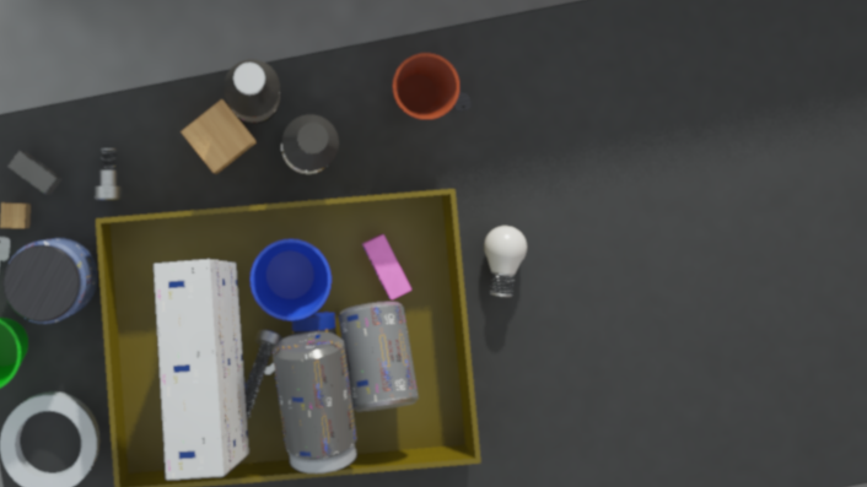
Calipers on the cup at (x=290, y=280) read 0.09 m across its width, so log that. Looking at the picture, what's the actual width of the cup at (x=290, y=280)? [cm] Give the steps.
Actual span = 9.0 cm (from the question)
There's nothing to calculate: the width is 9.0 cm.
